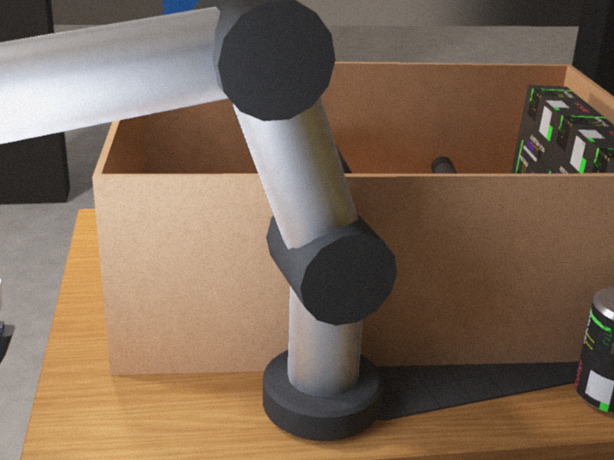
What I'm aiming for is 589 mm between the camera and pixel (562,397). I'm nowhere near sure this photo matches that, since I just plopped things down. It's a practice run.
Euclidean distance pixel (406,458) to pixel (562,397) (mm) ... 192
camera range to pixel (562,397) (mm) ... 843
